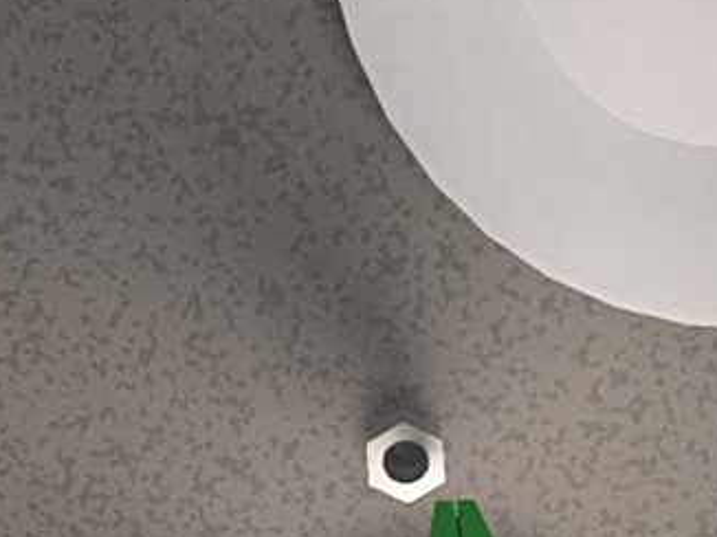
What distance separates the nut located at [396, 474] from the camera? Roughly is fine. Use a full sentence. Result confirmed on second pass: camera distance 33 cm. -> The camera sees the nut located at [396, 474] at a depth of 33 cm.
